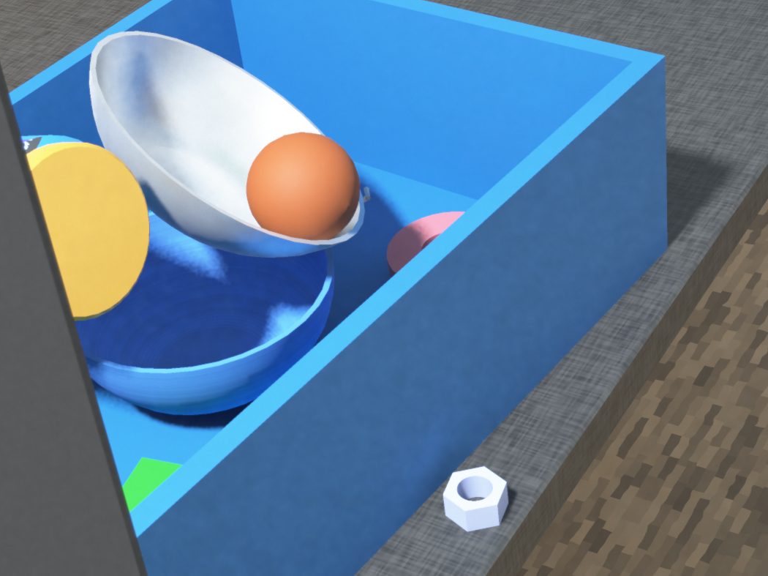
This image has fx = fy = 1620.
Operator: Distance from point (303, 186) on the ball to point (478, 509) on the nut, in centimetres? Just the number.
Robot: 17.4
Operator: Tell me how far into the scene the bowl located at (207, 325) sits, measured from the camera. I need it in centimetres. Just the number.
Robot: 88.2
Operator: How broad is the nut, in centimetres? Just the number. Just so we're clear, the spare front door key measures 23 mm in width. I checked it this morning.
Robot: 2.8
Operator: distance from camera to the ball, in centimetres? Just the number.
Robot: 78
